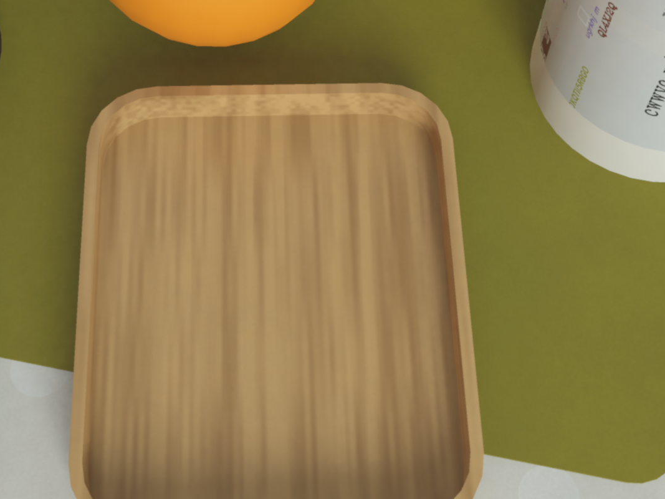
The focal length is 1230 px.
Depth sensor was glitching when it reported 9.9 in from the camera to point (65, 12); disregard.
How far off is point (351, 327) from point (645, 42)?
3.8 in
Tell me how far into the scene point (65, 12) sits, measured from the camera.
13.5 in
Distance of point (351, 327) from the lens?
11.8 in
